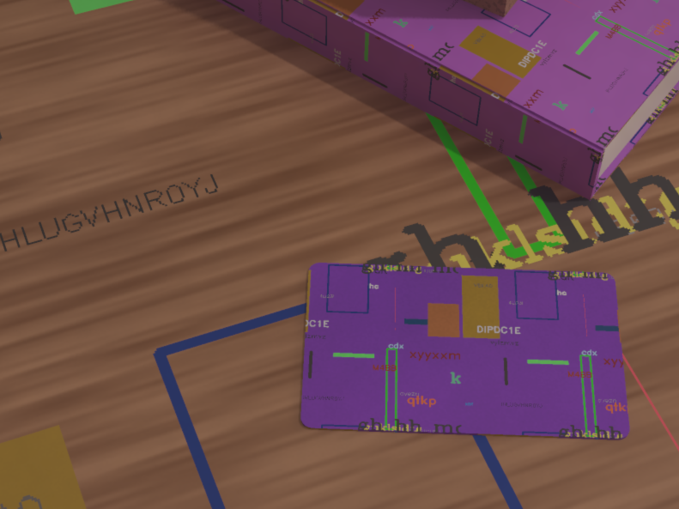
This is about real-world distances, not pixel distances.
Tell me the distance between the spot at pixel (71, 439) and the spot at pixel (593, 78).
Approximately 182 mm.
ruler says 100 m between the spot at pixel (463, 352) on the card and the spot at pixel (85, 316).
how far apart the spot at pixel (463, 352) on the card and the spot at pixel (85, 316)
That 100 m doesn't fit this picture. I'd estimate 104 mm.
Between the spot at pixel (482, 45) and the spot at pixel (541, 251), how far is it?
Approximately 66 mm.
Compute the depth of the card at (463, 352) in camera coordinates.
Approximately 396 mm.
